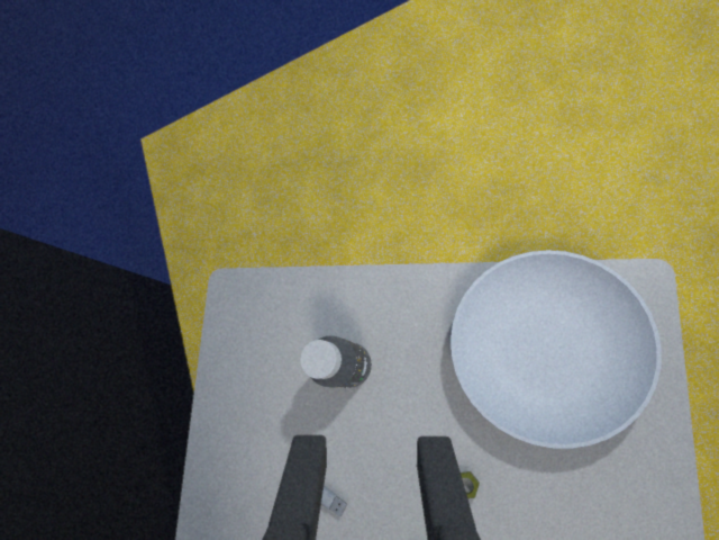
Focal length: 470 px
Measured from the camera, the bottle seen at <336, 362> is 14.6 inches away.
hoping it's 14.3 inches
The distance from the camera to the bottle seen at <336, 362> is 14.6 inches.
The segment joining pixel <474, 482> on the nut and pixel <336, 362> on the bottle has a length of 6.1 inches.
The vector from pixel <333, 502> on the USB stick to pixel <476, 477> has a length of 5.1 inches.
